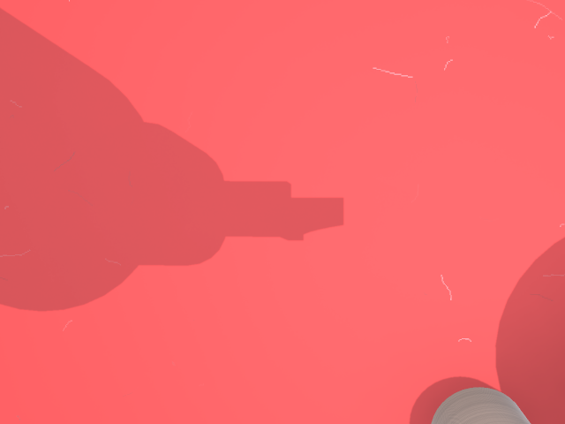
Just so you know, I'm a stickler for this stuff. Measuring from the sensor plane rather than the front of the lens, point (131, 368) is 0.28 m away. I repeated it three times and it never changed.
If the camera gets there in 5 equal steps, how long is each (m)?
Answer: 0.056 m
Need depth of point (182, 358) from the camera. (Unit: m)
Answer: 0.278 m
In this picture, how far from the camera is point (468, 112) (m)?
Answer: 0.257 m
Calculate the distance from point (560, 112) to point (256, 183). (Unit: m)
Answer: 0.13 m
